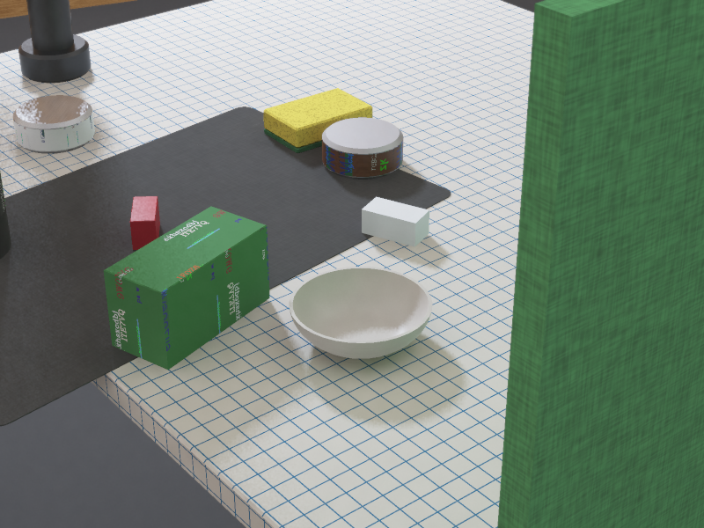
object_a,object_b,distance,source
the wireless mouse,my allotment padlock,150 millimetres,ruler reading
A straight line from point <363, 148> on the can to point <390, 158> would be 32 millimetres long.
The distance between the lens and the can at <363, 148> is 1326 millimetres.
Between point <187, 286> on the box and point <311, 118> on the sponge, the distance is 415 millimetres.
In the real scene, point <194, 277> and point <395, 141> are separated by 371 millimetres, point to point.
